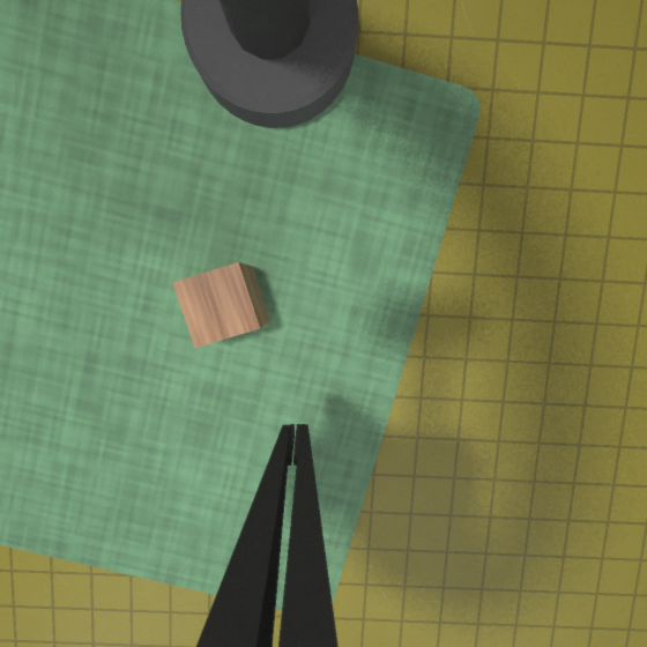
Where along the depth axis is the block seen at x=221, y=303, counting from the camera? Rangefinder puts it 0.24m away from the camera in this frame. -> 0.24m.
